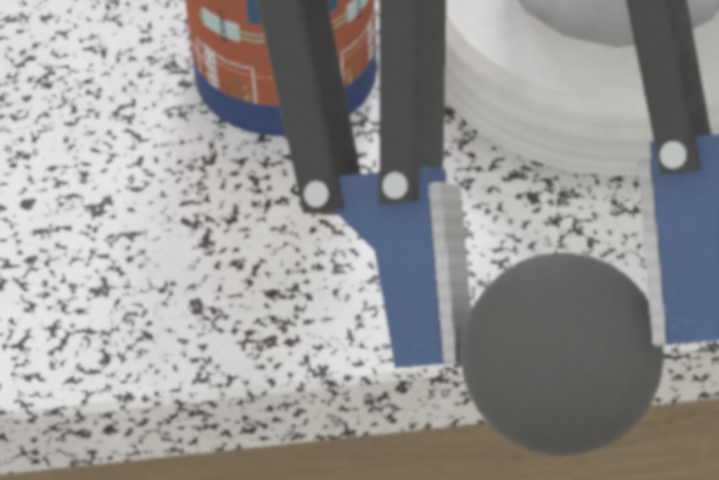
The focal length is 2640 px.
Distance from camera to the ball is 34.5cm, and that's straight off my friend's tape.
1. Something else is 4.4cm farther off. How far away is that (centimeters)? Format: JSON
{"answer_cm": 38.9}
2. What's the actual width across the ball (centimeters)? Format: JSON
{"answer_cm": 2.6}
